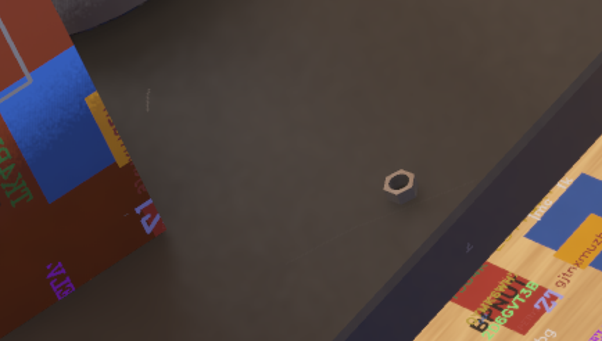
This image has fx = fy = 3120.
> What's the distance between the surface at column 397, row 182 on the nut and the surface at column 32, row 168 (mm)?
117 mm.
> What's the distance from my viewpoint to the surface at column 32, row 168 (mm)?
981 mm.
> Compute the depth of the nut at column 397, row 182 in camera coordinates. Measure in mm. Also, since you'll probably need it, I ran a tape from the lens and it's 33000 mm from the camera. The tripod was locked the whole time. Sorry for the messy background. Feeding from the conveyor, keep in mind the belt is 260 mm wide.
It looks closer to 1002 mm, so I'd double-check that 33000 mm.
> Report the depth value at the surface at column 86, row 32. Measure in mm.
1106 mm.
